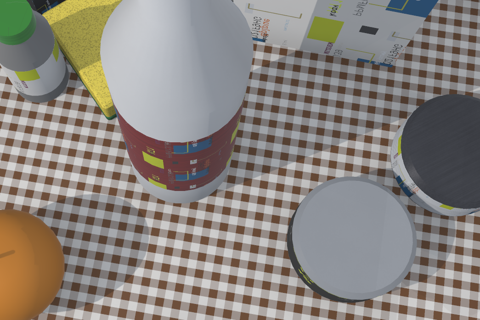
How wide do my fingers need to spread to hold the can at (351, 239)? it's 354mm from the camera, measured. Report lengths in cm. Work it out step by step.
Distance from the camera ~ 35.4 cm (as stated)
Edge pixels: (290, 259), (411, 219)
Span in pixels = sqrt((411 - 290)**2 + (259 - 219)**2) = 127 px
Focal length ~ 690 px
Real span = distance from the camera * span in pixels / focal length = 35.4 * 127 / 690 = 6.5 cm
